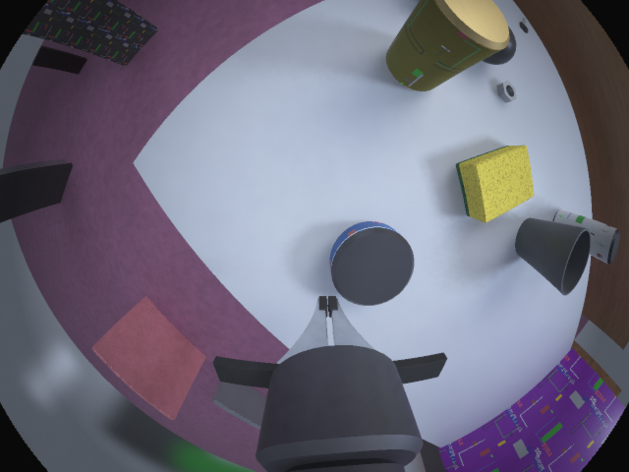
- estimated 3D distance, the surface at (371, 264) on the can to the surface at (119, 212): 161 centimetres.
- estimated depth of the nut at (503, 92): 16 centimetres.
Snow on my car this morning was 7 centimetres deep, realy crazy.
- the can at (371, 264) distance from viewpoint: 20 centimetres.
